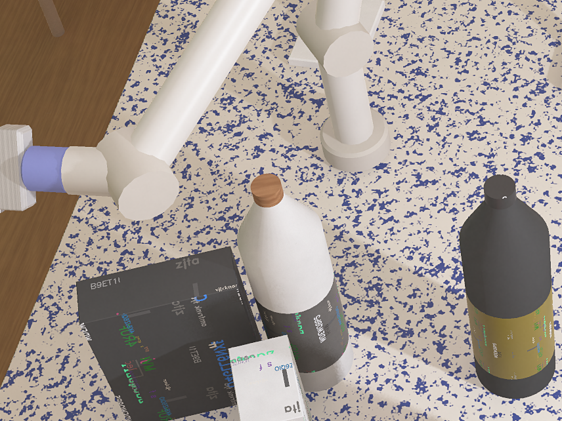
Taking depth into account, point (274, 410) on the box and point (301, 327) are 0.12 metres apart.
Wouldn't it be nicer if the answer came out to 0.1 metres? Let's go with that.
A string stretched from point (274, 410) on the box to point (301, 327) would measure 0.12 metres.
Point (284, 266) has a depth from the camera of 1.45 metres.
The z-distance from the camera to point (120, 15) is 3.2 metres.
